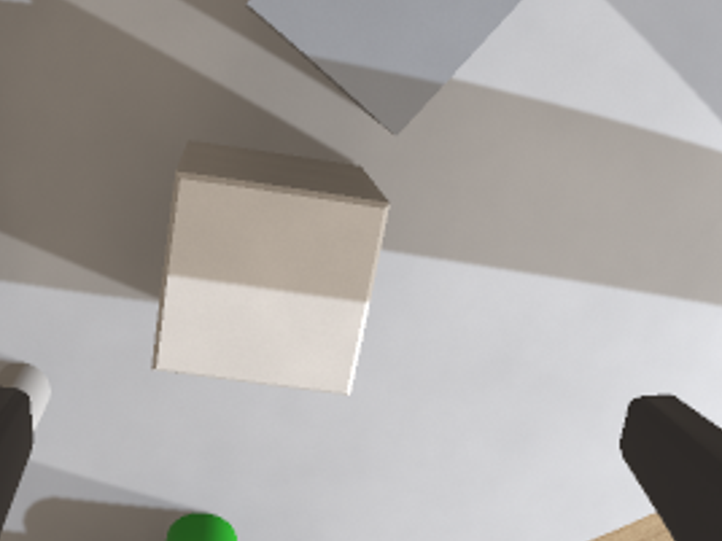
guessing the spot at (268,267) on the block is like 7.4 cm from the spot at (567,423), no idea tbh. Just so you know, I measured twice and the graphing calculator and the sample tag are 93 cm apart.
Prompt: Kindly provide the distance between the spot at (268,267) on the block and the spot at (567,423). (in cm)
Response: approx. 15.1 cm

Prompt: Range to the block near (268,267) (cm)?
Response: approx. 21.2 cm

